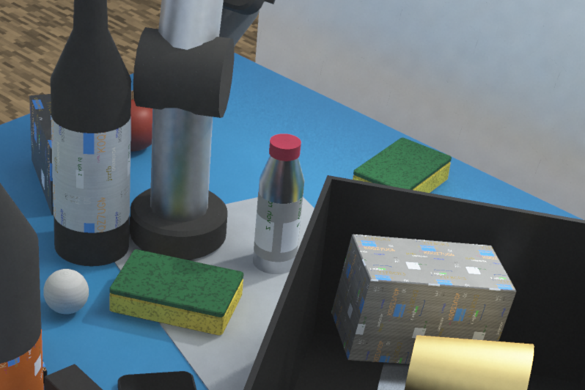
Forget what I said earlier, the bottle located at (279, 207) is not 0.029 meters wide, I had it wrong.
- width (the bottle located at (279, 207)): 0.044 meters
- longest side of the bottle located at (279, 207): 0.144 meters
